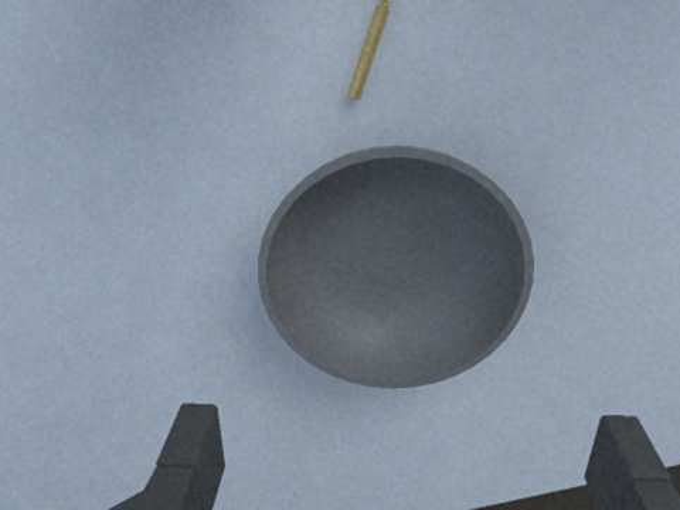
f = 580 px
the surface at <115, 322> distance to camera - 0.243 meters
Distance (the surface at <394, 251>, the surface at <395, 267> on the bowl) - 0.007 meters
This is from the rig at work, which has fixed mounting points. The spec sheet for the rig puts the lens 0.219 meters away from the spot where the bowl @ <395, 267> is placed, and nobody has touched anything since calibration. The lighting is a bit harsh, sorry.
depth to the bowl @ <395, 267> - 0.219 meters
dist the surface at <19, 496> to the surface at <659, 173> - 0.327 meters
